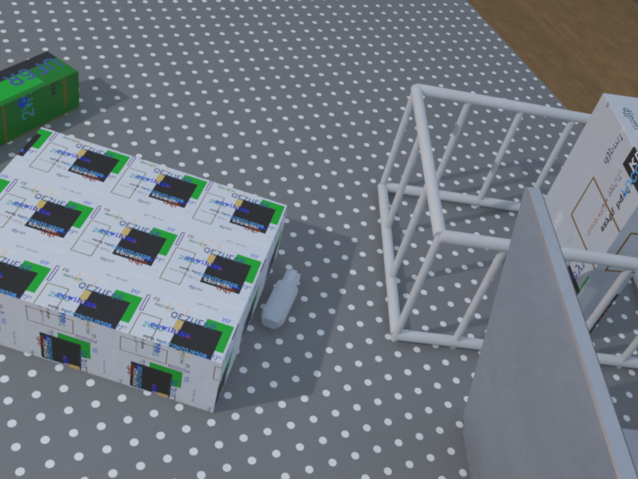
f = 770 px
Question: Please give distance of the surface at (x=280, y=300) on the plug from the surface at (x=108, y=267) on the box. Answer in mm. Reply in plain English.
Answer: The surface at (x=280, y=300) on the plug and the surface at (x=108, y=267) on the box are 134 mm apart.

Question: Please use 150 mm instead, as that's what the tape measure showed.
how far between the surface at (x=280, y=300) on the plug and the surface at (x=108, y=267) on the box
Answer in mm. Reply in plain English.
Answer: Measured in 3D, the distance from the surface at (x=280, y=300) on the plug to the surface at (x=108, y=267) on the box is 150 mm.

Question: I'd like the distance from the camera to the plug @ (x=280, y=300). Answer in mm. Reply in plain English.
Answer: Along the camera's viewing axis, the plug @ (x=280, y=300) is 654 mm out.

